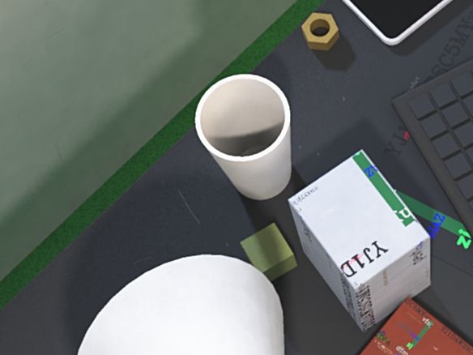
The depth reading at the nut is 41.3 in.
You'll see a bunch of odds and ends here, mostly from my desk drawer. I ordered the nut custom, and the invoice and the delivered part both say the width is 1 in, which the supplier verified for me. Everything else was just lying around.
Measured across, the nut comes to 1 in.
